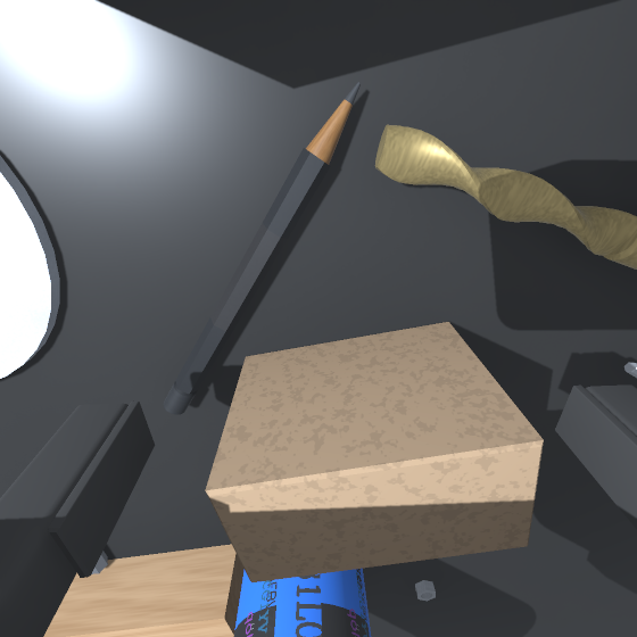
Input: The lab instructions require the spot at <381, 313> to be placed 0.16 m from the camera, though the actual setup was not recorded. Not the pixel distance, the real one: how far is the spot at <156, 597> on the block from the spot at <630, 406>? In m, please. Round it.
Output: 0.19
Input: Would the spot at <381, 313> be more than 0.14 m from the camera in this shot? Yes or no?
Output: No.
